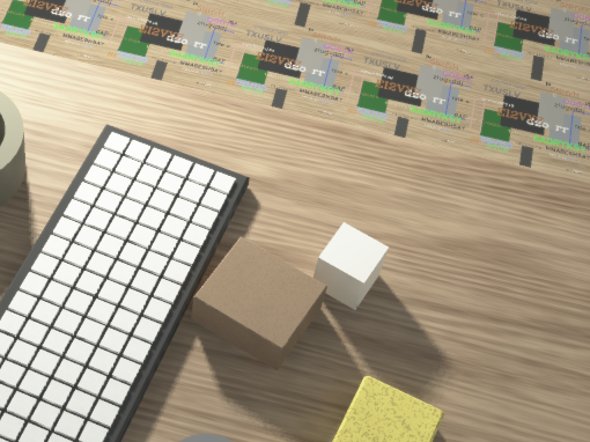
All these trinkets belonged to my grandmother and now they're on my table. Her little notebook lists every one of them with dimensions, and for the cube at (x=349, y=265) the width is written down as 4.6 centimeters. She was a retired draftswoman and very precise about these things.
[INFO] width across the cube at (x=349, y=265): 4.6 centimeters
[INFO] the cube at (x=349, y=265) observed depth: 102 centimeters
